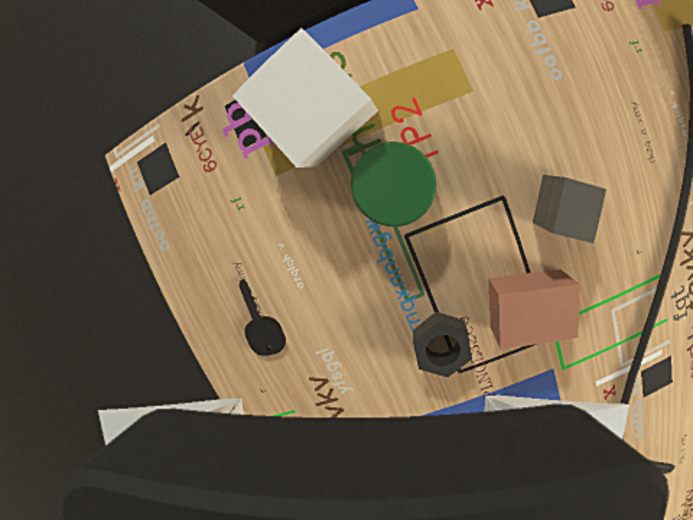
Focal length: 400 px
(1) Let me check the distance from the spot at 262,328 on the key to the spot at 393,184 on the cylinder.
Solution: Approximately 0.126 m.
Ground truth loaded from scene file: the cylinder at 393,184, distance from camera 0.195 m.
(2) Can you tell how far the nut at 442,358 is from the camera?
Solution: Approximately 0.233 m.
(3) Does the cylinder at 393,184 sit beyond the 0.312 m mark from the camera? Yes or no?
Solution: No.
